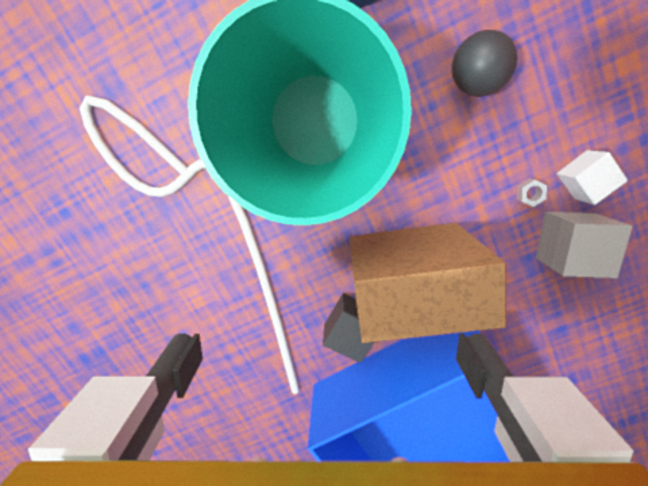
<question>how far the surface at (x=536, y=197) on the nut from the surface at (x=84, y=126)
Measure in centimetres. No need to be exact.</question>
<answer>That's roughly 32 cm.</answer>
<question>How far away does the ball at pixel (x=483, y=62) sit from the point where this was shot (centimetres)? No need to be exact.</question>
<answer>Looks like 21 cm.</answer>
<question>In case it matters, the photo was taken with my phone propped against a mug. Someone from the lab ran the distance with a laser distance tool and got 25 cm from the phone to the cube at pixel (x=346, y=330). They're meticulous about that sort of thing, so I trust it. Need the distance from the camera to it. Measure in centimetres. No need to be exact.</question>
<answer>It's 25 cm away.</answer>
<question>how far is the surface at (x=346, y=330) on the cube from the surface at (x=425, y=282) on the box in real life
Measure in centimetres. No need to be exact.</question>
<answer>It comes to 9 cm.</answer>
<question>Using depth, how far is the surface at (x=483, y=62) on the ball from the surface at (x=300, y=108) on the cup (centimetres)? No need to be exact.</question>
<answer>I get 11 cm.</answer>
